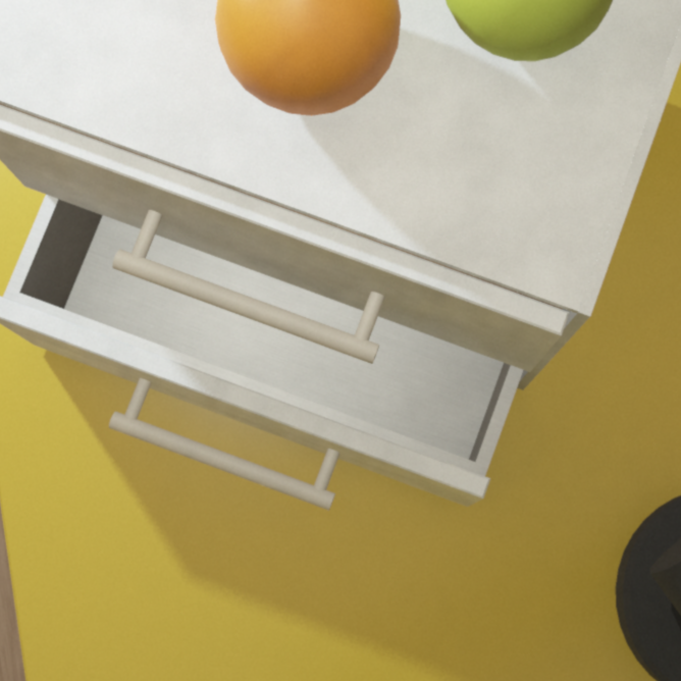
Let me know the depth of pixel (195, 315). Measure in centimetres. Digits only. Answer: 92.7
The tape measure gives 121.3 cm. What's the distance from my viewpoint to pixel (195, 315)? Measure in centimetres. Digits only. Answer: 121.3
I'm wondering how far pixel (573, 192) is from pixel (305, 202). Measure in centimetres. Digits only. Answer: 16.6
